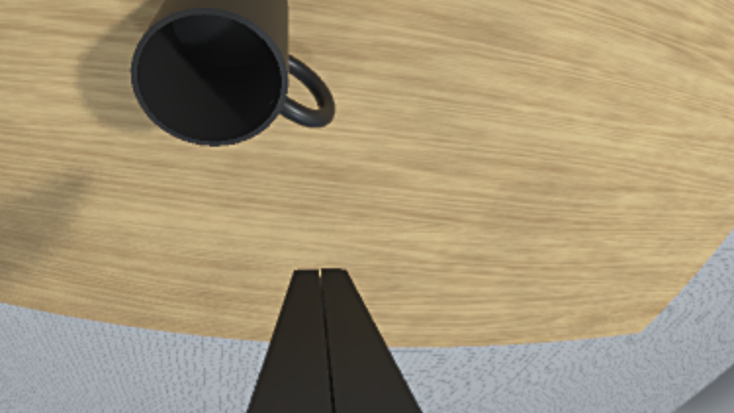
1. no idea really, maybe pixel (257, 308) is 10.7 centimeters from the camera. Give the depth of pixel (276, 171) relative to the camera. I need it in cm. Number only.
35.2
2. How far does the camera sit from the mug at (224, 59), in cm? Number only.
27.9
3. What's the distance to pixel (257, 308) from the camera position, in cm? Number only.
47.3
